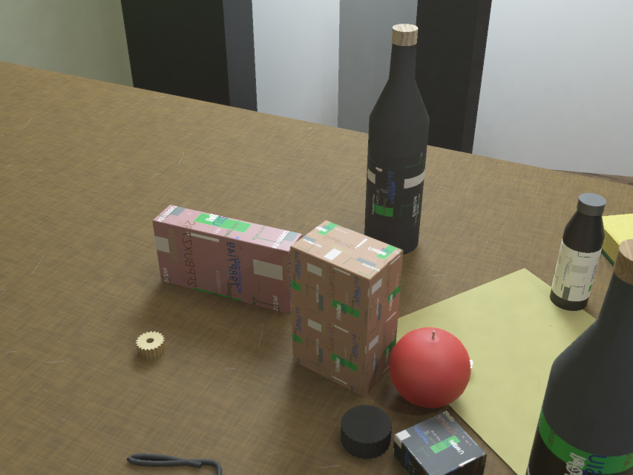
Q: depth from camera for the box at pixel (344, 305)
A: 72.6 centimetres
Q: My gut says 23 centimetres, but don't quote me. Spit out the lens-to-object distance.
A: 72.6 centimetres
